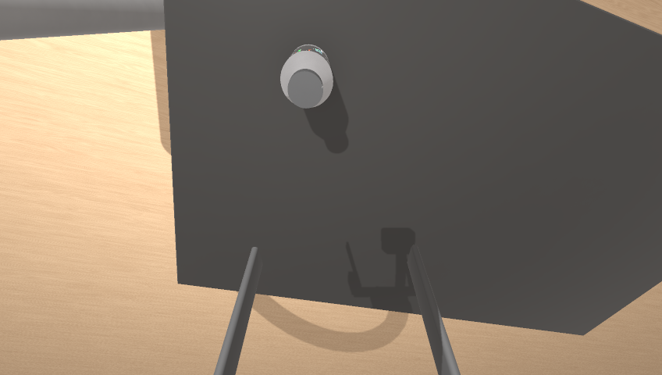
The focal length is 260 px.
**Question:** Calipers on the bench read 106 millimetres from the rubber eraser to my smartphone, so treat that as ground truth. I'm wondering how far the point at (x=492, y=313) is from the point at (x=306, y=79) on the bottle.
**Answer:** 721 millimetres

